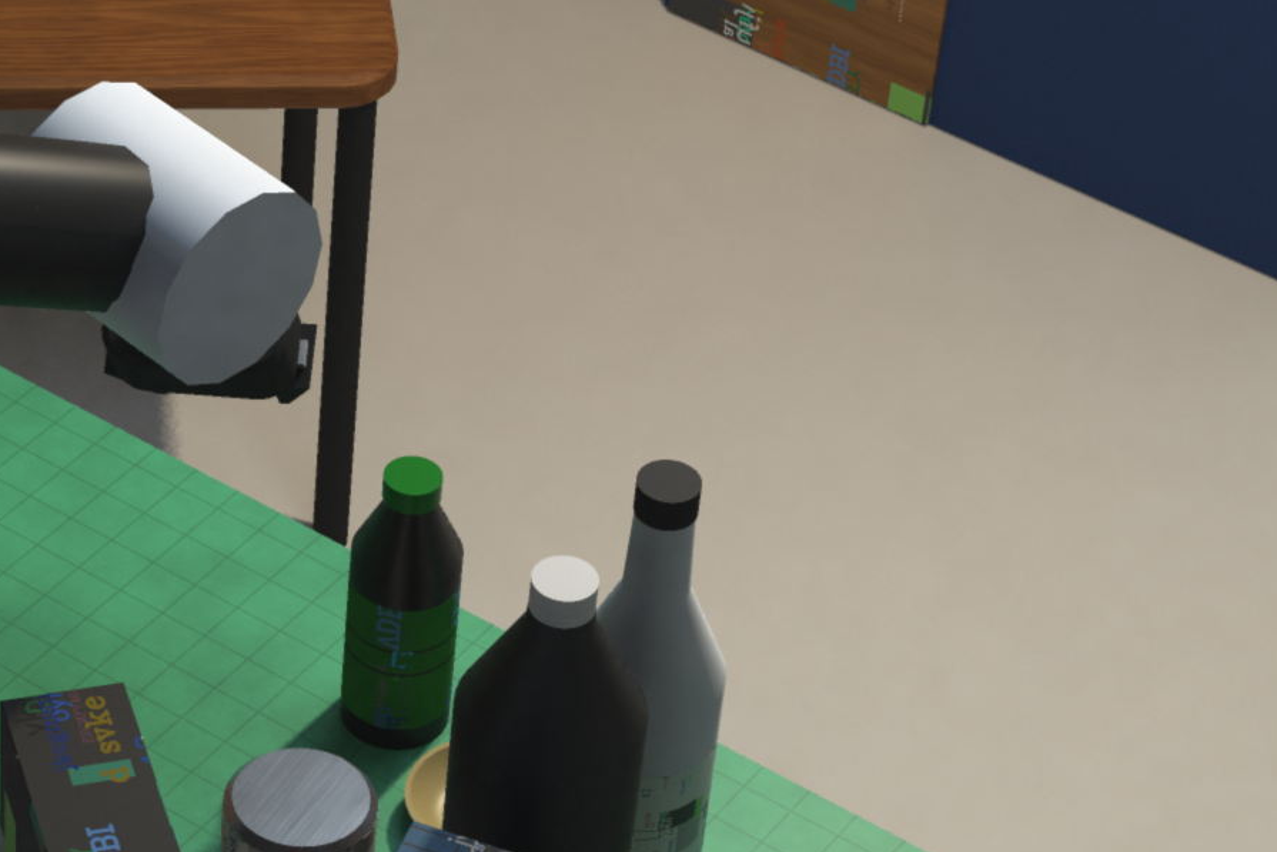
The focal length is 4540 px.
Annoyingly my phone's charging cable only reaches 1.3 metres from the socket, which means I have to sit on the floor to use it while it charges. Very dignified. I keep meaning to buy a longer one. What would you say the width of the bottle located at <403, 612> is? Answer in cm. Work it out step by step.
Distance from the camera ≈ 229.1 cm
Endpoints: (347, 598), (458, 607)
Size in pixels = sqrt((458 - 347)^2 + (607 - 598)^2) = 111 px
Real size = distance from the camera * size in pixels / focal length = 229.1 * 111 / 4540 = 5.6 cm
